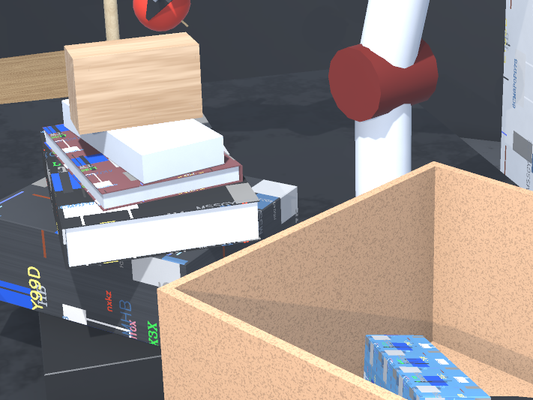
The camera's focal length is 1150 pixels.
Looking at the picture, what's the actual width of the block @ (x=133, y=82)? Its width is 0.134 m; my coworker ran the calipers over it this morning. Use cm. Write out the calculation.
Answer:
Actual size = 13.4 cm (given)
So the width is 13.4 cm.
